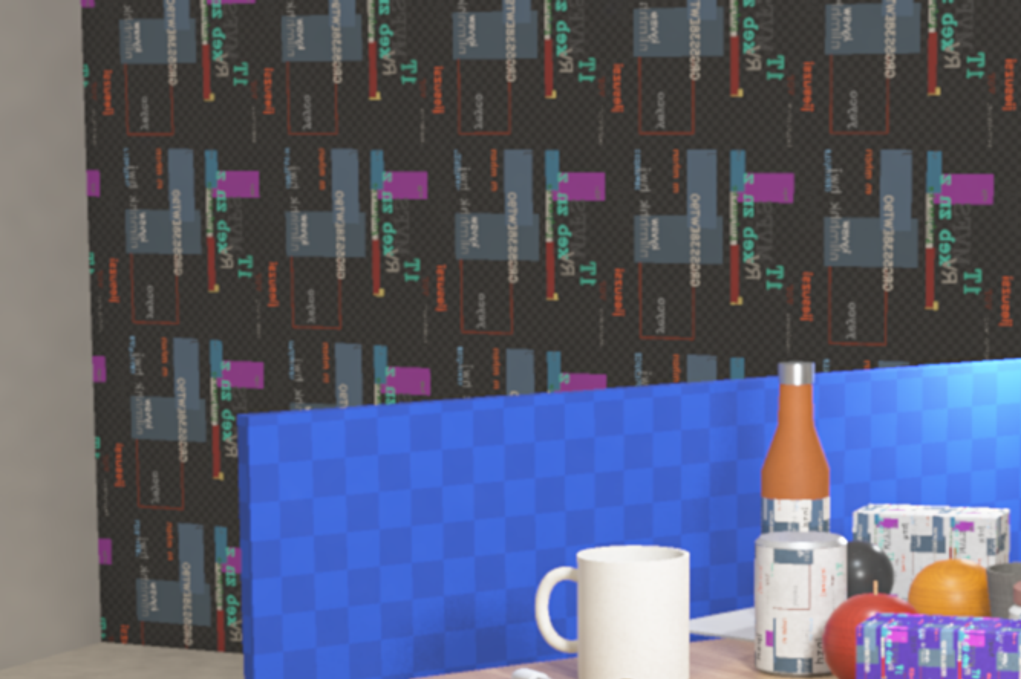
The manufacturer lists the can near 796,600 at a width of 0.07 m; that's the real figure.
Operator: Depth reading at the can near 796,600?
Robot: 2.51 m
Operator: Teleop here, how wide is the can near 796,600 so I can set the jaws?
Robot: 0.07 m
